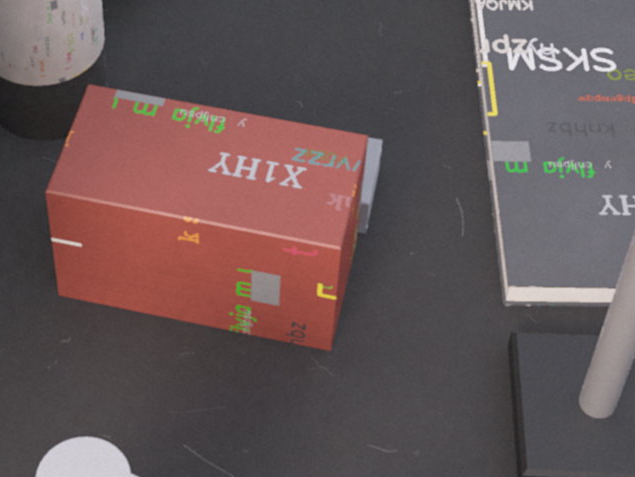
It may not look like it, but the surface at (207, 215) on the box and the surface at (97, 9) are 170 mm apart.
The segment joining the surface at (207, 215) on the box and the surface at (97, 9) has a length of 170 mm.
